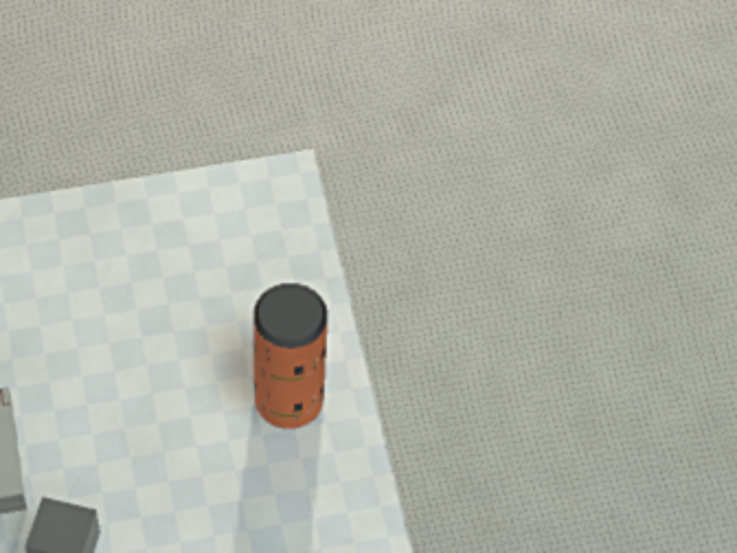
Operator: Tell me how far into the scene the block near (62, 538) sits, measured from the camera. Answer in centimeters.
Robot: 146 cm
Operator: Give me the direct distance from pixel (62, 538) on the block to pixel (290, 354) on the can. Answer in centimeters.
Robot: 21 cm
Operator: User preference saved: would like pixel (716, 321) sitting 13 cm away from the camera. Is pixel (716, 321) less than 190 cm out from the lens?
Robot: no
